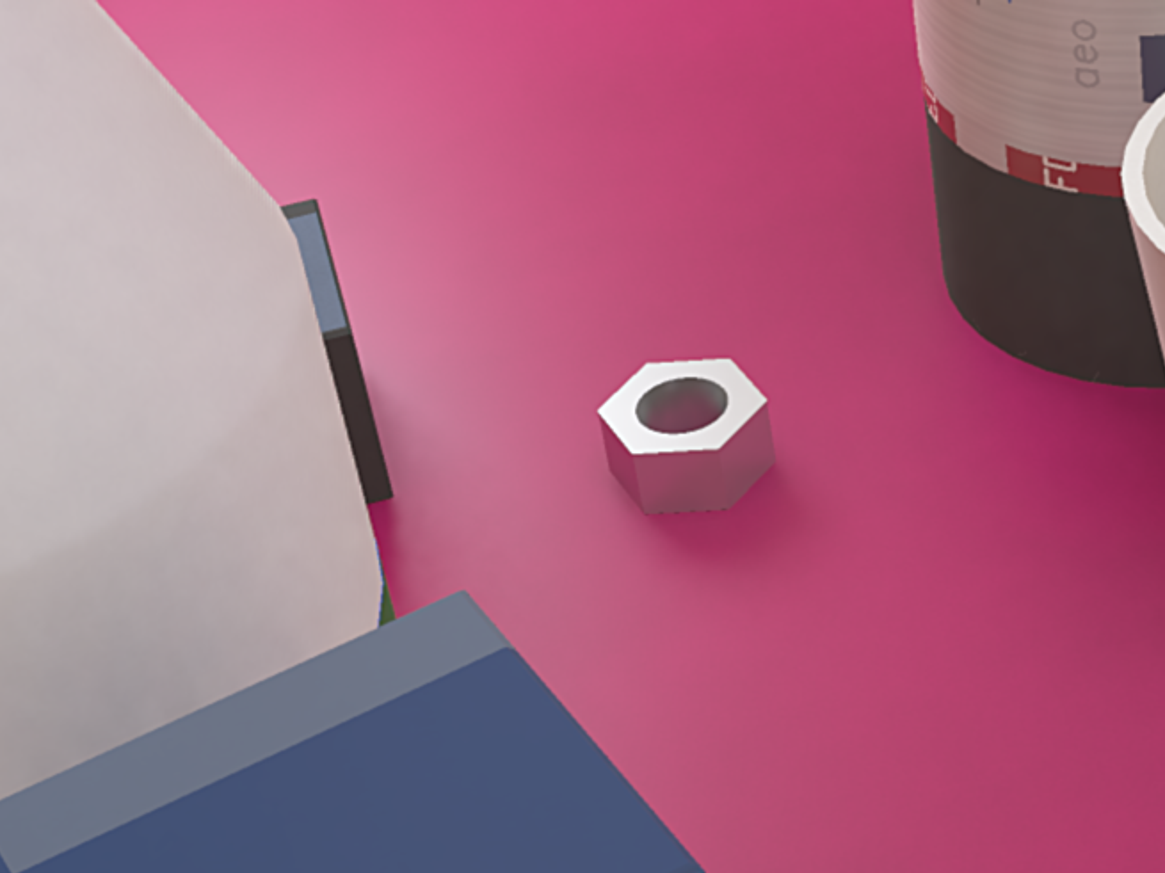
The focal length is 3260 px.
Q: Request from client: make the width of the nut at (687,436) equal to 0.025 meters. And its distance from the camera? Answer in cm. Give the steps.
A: Actual size ≈ 2.9 cm
Endpoints: (604, 442), (770, 431)
Apparent size = √((770 - 604)² + (442 - 431)²) = 166 px
Depth = focal length · actual size / apparent size = 3260 · 2.9 / 166 = 57.0 cm
